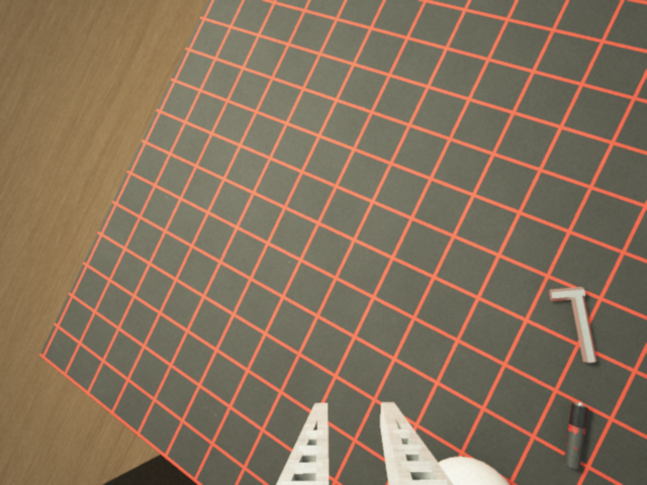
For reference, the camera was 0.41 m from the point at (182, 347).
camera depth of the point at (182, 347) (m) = 0.41
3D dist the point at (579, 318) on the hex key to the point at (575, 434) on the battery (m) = 0.08
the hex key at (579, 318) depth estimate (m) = 0.3
